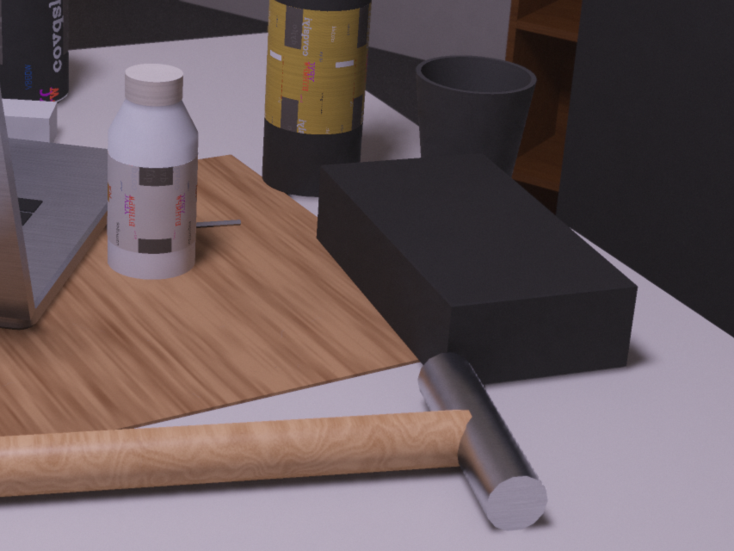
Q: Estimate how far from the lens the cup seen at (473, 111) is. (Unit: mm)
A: The distance between the lens and the cup seen at (473, 111) is 986 mm.
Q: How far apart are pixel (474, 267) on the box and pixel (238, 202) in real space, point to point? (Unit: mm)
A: As the crow flies, pixel (474, 267) on the box to pixel (238, 202) is 219 mm.
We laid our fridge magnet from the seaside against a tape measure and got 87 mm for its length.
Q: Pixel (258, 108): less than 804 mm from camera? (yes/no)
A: no
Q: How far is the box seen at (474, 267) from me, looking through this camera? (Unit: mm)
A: In camera coordinates, the box seen at (474, 267) has a depth of 839 mm.
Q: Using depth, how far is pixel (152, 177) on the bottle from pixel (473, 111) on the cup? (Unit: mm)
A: Pixel (152, 177) on the bottle and pixel (473, 111) on the cup are 206 mm apart.
